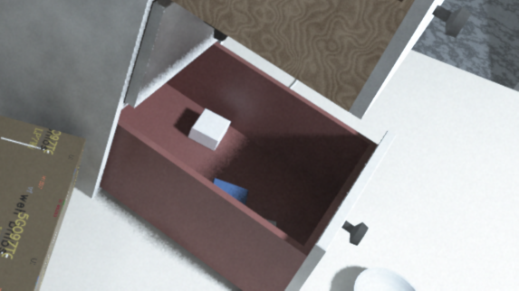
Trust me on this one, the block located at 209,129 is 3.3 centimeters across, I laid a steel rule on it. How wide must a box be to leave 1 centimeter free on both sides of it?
That comes to 5.3 centimeters.

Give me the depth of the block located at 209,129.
Depth: 75.3 centimeters.

